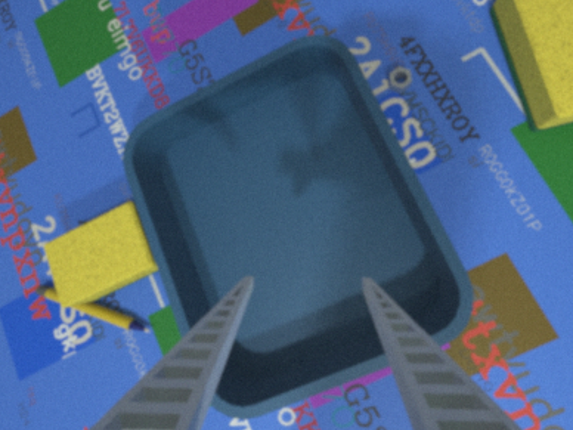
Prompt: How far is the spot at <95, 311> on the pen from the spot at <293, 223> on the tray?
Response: 188 mm

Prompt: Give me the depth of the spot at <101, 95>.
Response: 282 mm

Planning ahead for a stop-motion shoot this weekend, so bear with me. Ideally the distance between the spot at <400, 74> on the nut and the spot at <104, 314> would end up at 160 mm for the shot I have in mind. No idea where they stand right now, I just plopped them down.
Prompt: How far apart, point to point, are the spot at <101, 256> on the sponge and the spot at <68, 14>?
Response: 263 mm

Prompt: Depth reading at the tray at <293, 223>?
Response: 230 mm

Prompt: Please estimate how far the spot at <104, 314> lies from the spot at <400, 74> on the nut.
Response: 320 mm

